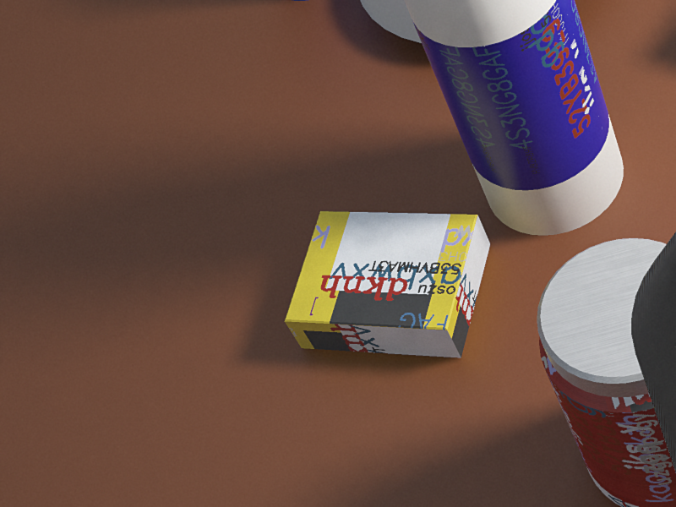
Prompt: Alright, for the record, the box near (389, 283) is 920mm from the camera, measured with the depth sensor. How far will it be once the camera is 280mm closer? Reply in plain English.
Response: It works out to 640mm.

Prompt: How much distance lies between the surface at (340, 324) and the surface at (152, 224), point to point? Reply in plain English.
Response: 195mm

